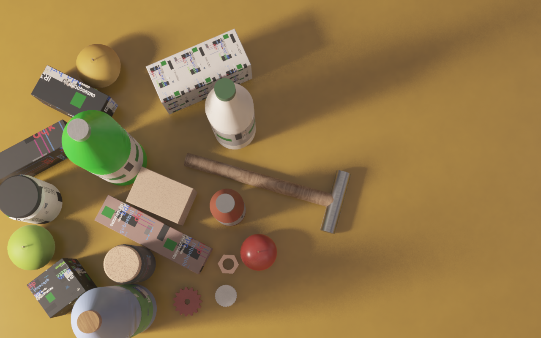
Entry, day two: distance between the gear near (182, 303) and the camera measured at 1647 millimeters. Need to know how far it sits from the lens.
1647 millimeters
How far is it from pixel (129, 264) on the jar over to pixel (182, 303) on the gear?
219 millimeters
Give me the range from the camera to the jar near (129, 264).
1478 millimeters
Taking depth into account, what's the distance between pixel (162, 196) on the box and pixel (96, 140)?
288 millimeters
